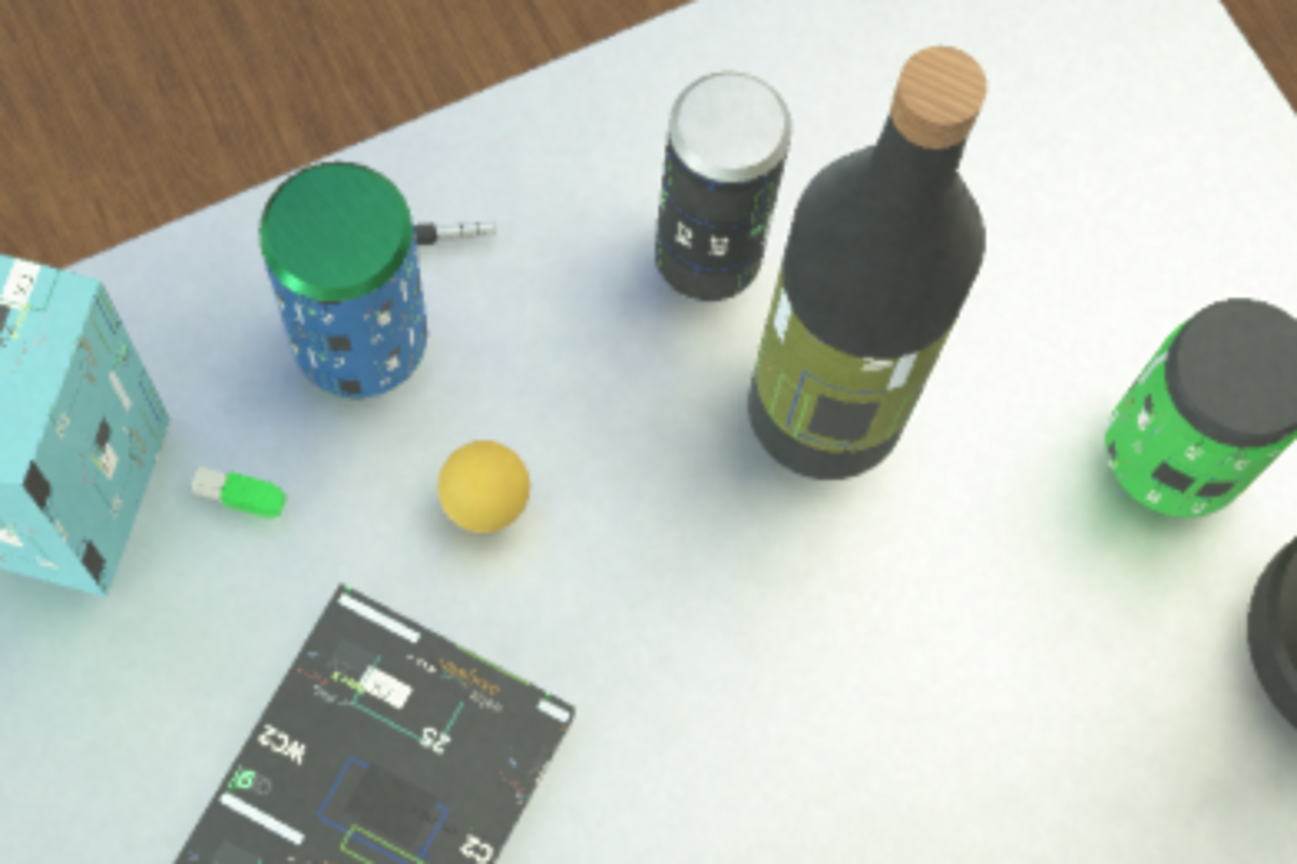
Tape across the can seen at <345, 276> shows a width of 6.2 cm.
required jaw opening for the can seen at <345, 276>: 6.2 cm
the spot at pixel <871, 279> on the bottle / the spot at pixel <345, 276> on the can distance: 22.8 cm
